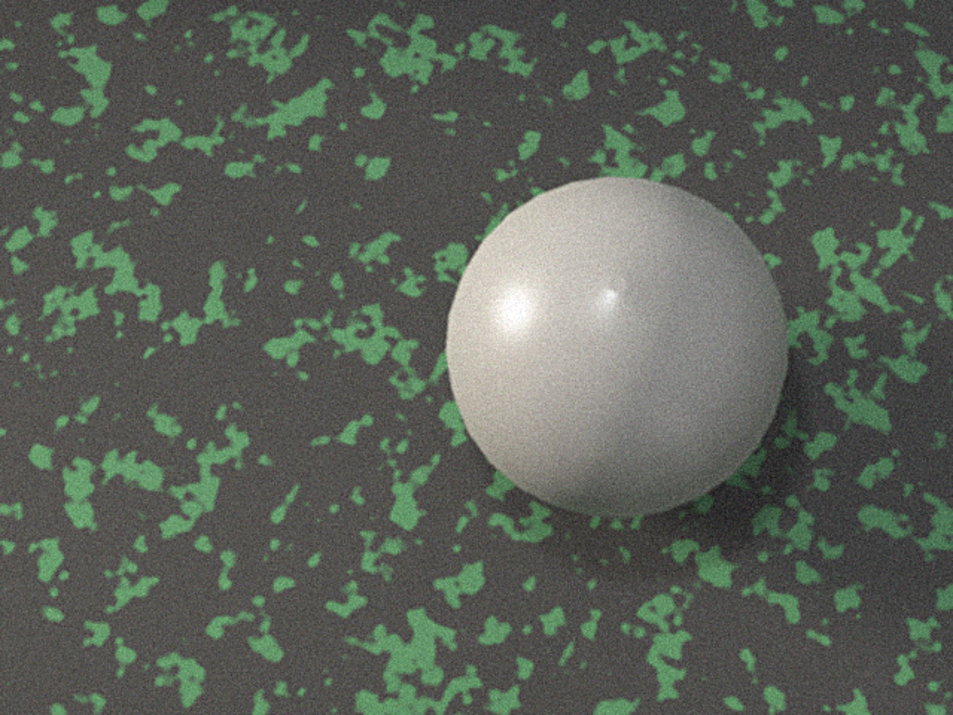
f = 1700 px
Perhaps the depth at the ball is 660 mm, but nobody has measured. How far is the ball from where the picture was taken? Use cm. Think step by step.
Real size ≈ 6.9 cm
Opposite edges: (454, 302), (780, 391)
Size in the image = √((780 - 454)² + (391 - 302)²) = 338 px
Depth = focal length · real size / size in the image = 1700 · 6.9 / 338 = 34.7 cm
